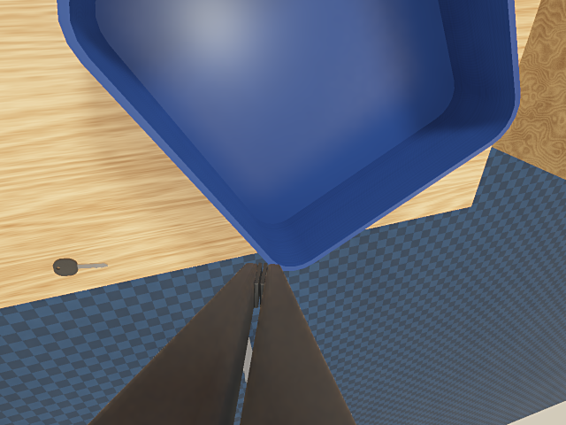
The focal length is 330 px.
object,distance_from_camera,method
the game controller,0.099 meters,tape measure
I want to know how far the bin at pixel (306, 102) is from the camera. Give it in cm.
34 centimeters

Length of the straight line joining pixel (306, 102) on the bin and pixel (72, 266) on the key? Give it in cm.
31.3 centimeters

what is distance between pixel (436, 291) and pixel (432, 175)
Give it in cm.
193.5 centimeters

